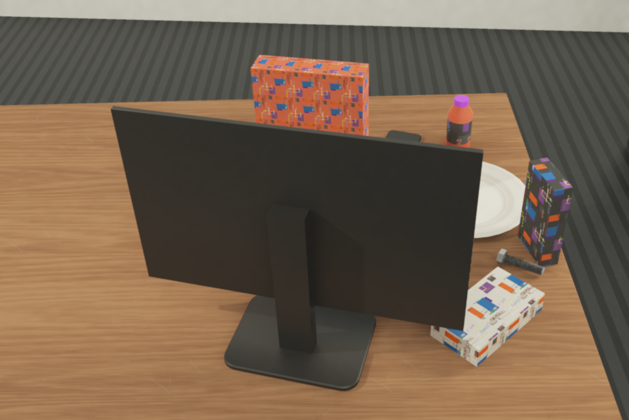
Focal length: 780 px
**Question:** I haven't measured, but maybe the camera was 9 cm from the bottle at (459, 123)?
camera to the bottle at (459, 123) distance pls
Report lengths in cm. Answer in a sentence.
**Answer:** Its depth is about 164.2 cm.

